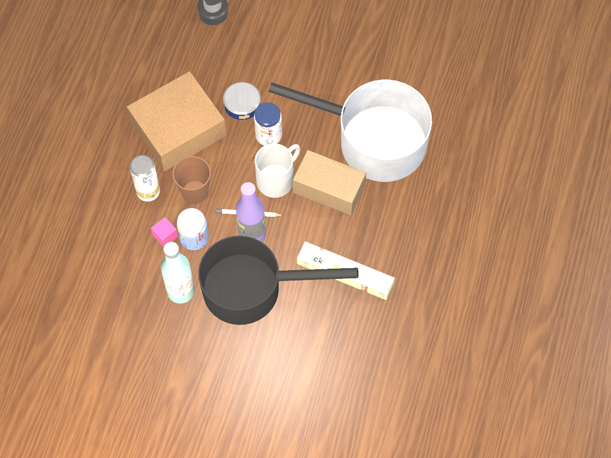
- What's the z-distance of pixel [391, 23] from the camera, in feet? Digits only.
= 10.9
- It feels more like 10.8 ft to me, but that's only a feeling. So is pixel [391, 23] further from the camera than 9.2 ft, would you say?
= yes
